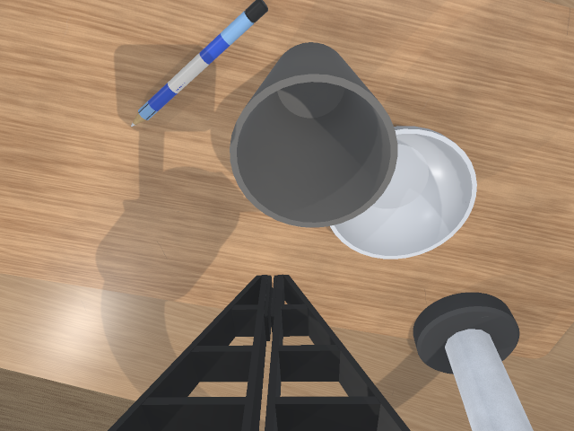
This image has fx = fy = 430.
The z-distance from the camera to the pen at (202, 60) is 26 centimeters.
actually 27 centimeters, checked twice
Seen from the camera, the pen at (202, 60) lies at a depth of 27 centimeters.
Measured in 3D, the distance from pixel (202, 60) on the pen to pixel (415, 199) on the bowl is 18 centimeters.
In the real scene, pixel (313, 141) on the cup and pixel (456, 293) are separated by 21 centimeters, point to point.
